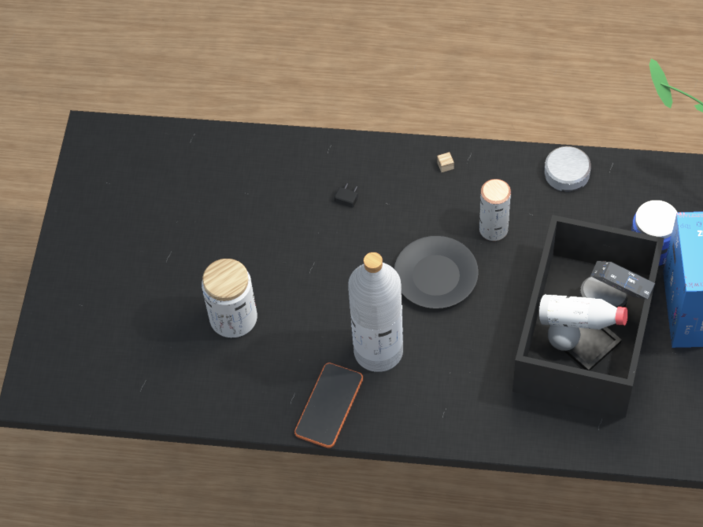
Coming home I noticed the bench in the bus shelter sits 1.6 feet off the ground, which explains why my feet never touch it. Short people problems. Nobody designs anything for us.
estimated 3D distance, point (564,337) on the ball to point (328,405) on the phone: 1.4 feet
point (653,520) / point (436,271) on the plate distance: 2.6 feet
